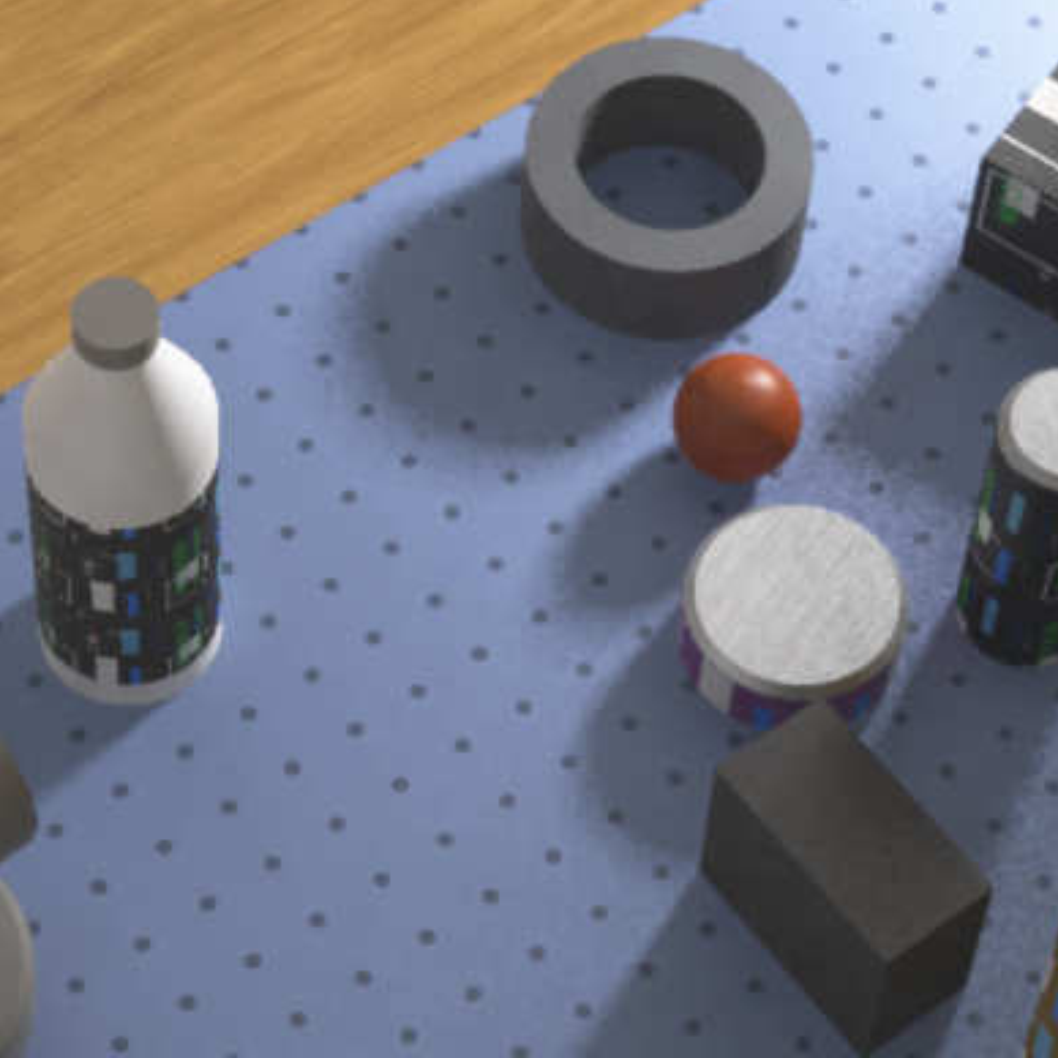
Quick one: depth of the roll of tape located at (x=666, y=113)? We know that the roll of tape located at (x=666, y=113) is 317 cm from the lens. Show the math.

Depth ≈ 317.0 cm, as given
No estimate is needed, so the answer is 317.0 cm.
